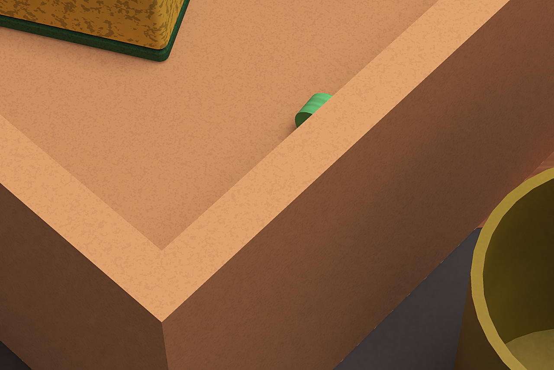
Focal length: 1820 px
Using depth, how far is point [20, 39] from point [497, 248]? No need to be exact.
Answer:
8 inches.
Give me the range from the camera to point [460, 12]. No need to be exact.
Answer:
18 inches.
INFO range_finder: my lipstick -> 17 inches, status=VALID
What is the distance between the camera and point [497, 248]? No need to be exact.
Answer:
19 inches.
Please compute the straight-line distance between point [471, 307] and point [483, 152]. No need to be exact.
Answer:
3 inches.
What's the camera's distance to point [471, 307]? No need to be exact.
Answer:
18 inches.
